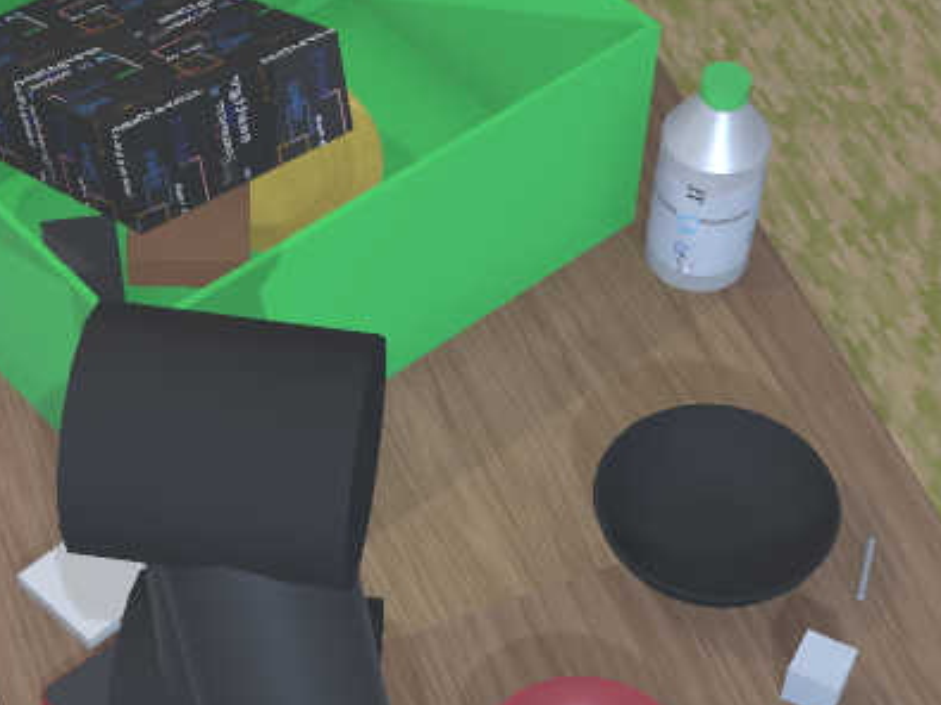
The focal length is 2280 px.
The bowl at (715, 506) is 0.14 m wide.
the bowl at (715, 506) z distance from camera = 1.33 m
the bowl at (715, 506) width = 0.14 m
